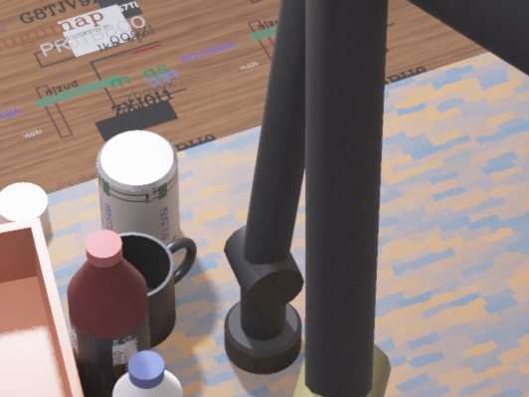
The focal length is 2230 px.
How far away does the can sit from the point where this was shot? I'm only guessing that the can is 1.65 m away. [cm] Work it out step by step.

Real span ~ 7.3 cm
Opposite edges: (98, 189), (178, 187)
Apparent span = sqrt((178 - 98)**2 + (189 - 187)**2) = 80 px
Distance = focal length * real span / apparent span = 2230 * 7.3 / 80 = 203.5 cm
